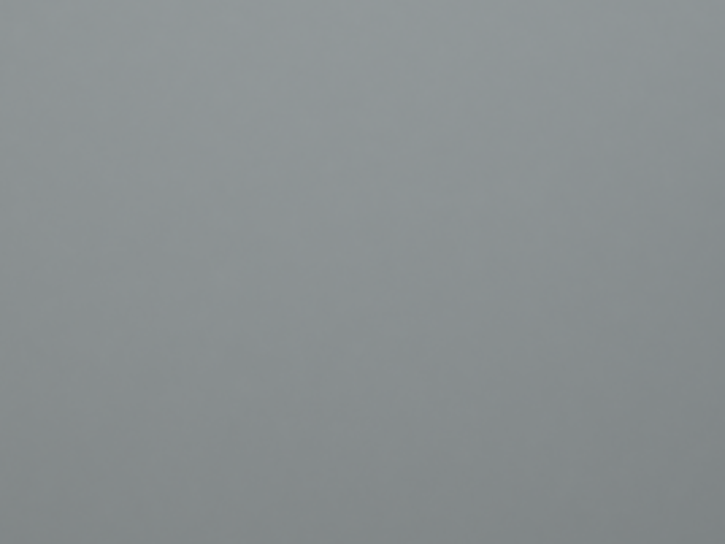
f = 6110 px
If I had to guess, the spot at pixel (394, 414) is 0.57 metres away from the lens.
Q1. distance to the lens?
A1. 1.32 metres

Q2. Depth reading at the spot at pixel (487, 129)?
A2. 1.34 metres

